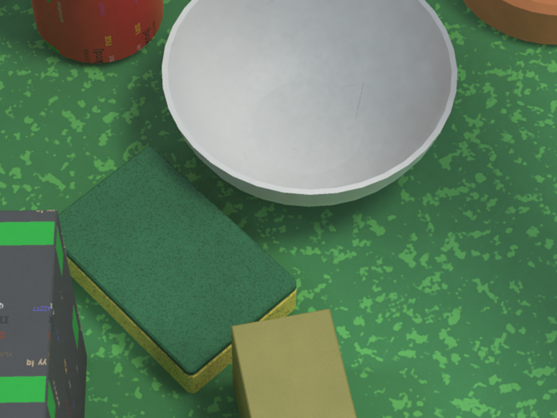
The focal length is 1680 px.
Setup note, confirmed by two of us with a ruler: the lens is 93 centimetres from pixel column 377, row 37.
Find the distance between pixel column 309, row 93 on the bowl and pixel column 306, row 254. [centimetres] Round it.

10 centimetres

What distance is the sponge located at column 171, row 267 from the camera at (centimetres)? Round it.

85 centimetres

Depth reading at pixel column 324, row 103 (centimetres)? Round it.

93 centimetres

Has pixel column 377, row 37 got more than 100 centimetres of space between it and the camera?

no

